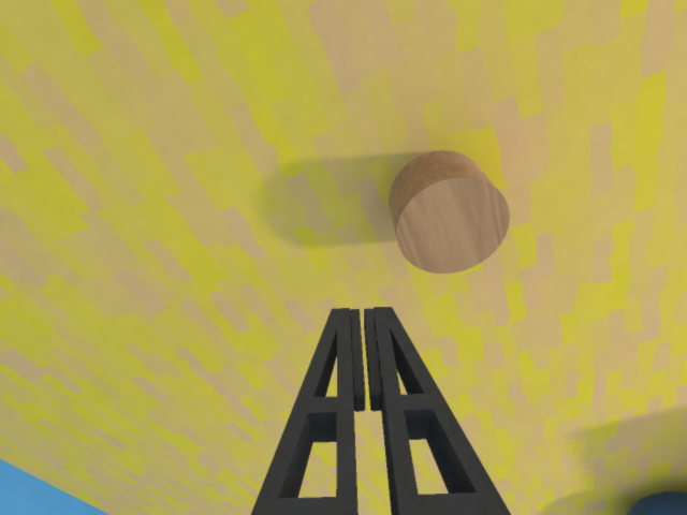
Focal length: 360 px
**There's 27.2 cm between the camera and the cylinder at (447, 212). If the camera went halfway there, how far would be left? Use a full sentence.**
That would be 13.6 cm.

